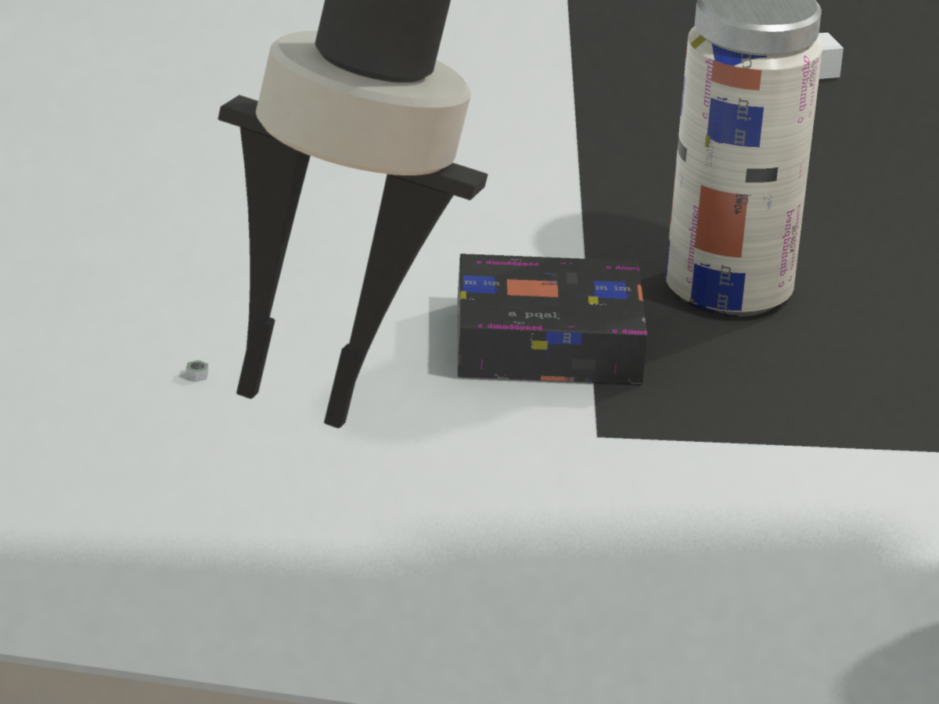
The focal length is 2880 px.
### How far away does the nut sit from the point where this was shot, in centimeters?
131 cm

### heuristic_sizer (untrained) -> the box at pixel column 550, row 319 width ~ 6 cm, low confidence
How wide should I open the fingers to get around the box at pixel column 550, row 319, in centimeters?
9 cm

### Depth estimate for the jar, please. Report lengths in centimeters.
134 cm

